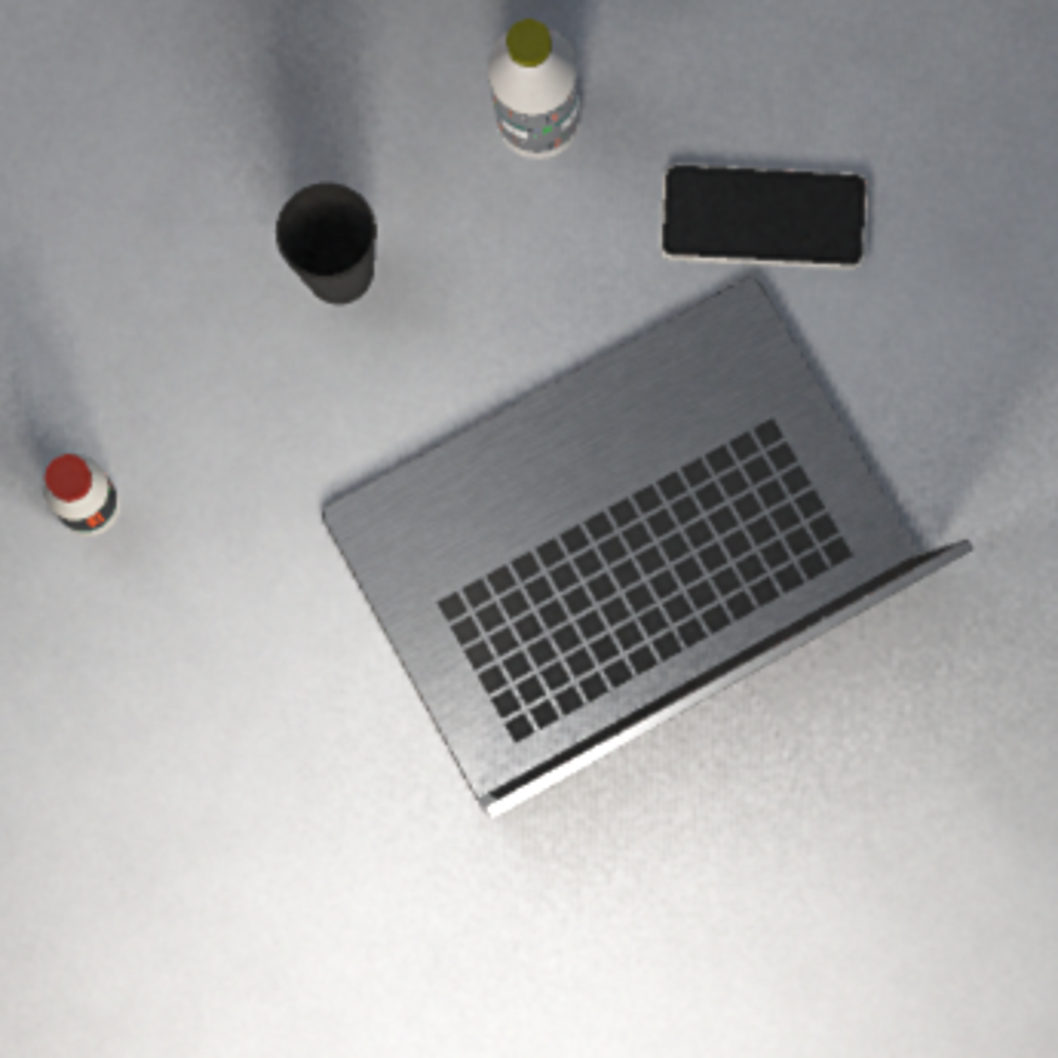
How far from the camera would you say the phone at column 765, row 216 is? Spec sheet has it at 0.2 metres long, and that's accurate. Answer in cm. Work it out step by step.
Real size ≈ 20.0 cm (your figure)
Edges: (664, 211), (866, 222)
Size in the image = √((866 - 664)² + (222 - 211)²) = 202 px
Focal length ≈ 3840 px
Depth = focal length · real size / size in the image = 3840 · 20.0 / 202 = 380.2 cm
